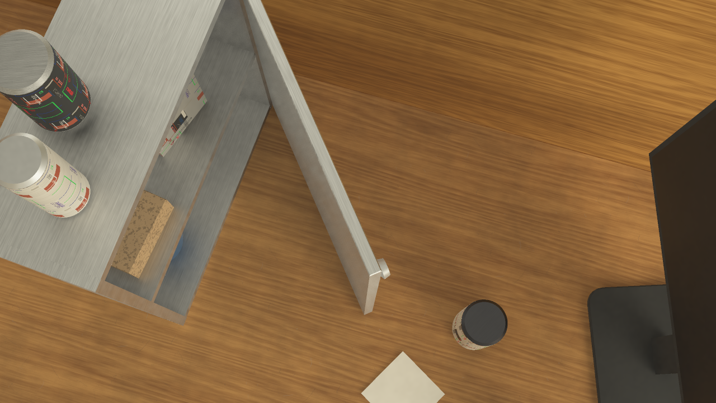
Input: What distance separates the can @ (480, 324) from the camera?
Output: 1177 mm
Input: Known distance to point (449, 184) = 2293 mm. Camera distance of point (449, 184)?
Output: 2293 mm
